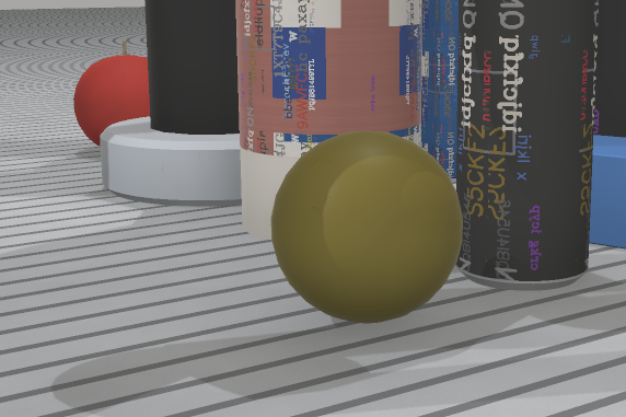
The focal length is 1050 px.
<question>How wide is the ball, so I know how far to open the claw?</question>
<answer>0.064 m</answer>
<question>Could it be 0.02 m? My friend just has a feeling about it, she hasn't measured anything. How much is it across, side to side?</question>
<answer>0.064 m</answer>
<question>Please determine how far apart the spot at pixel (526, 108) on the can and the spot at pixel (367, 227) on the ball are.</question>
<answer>0.09 m</answer>
